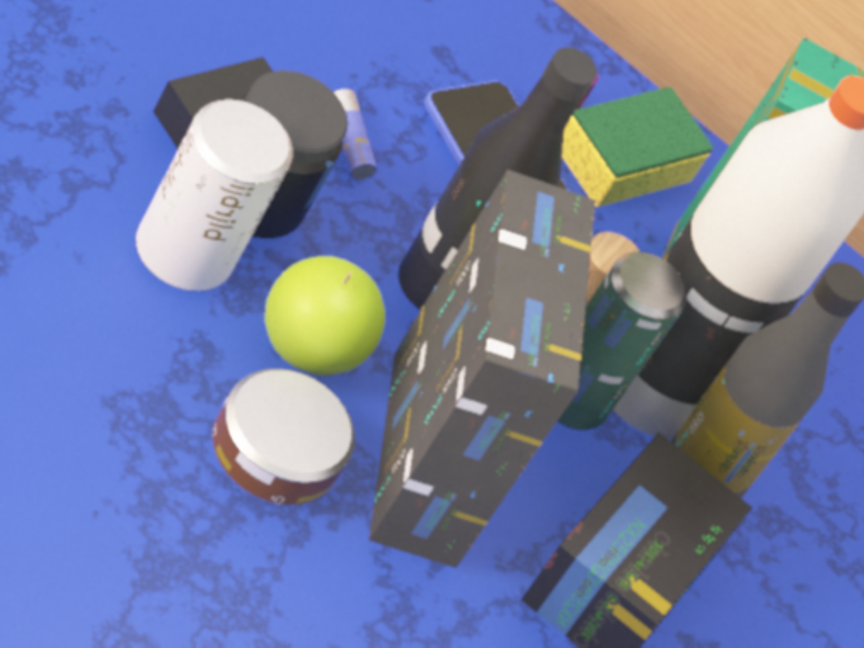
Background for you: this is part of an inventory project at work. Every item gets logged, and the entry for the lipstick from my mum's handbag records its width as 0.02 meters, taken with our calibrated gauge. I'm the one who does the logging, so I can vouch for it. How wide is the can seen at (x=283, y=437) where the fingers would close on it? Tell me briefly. The can seen at (x=283, y=437): about 0.08 meters.
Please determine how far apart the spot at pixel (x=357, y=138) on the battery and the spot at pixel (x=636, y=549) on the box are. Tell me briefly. ~0.37 meters
